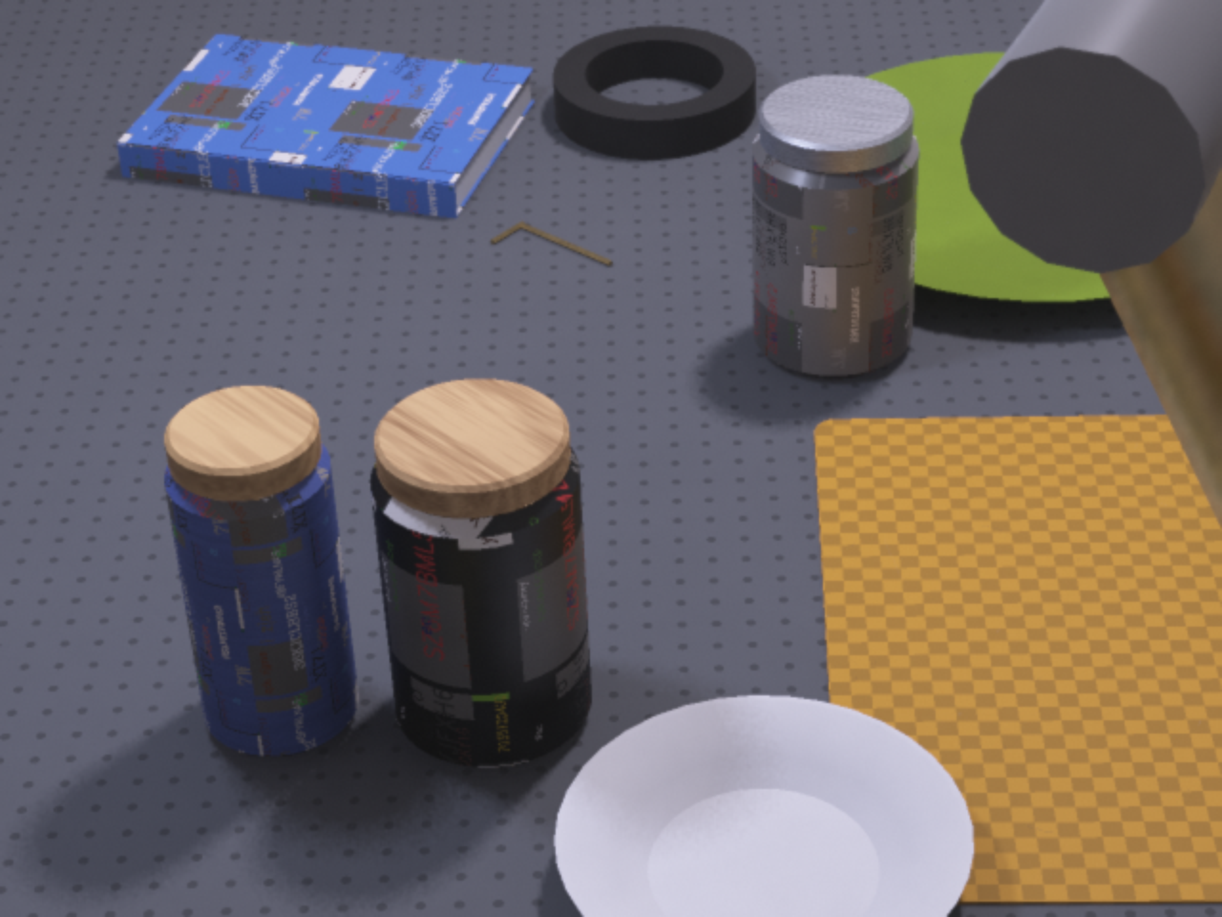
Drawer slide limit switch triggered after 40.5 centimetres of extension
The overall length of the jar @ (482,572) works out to 14.9 centimetres.
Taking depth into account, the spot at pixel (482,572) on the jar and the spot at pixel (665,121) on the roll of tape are 49.1 centimetres apart.
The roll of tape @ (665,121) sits 137.7 centimetres from the camera.
